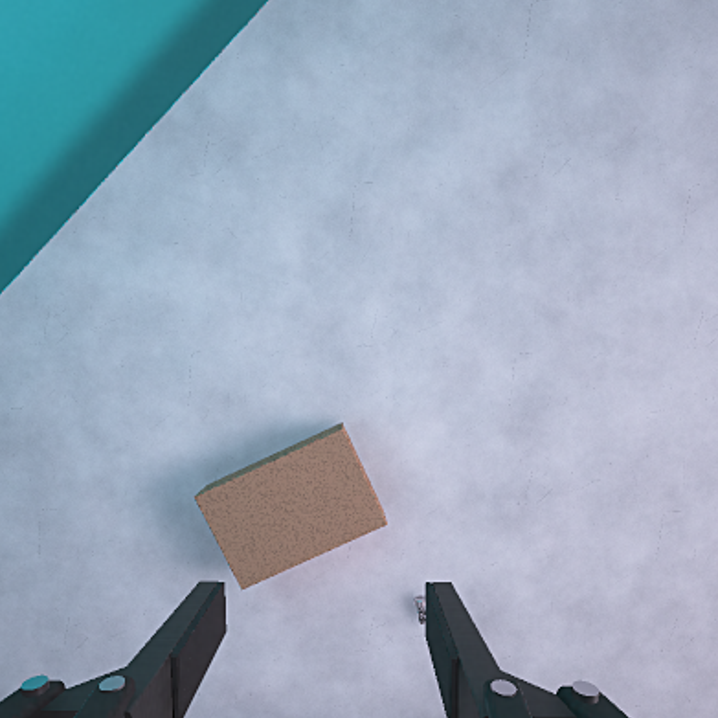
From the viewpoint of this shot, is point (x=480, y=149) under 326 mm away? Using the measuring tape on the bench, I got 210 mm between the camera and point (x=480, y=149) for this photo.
yep
